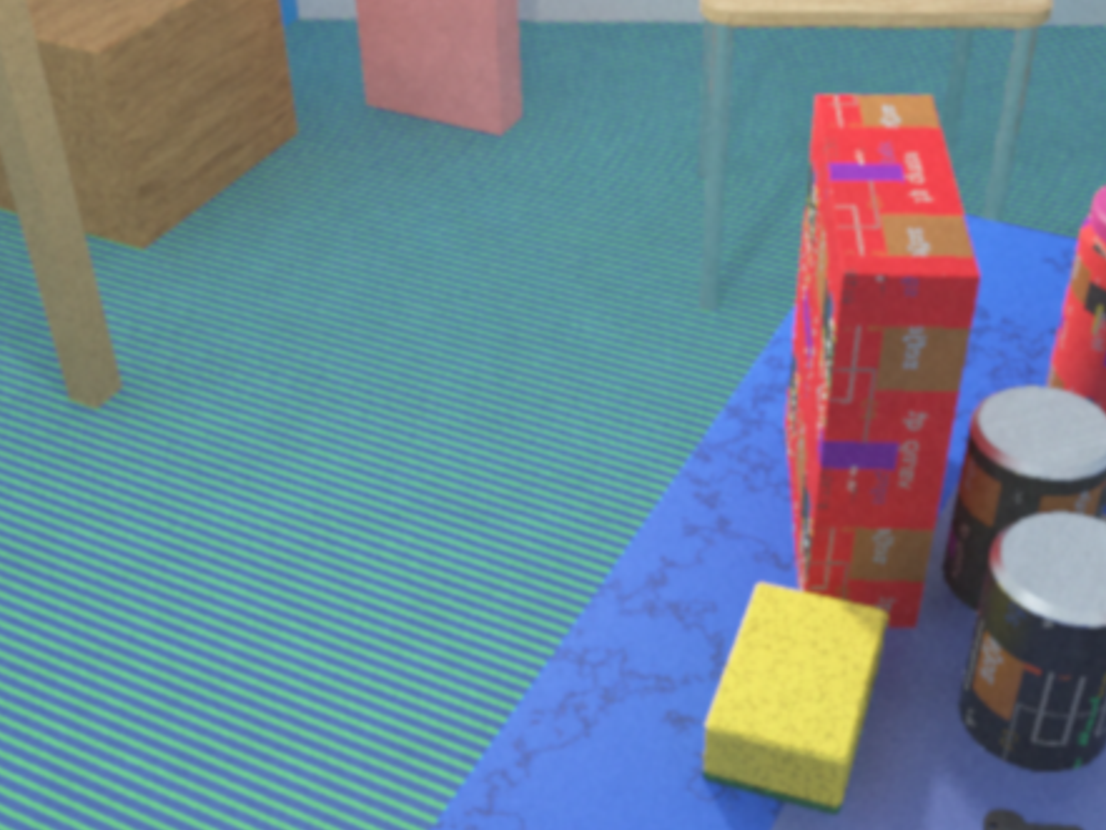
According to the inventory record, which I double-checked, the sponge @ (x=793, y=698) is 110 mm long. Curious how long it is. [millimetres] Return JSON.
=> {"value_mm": 110}
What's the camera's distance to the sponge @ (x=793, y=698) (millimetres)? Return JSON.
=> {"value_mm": 756}
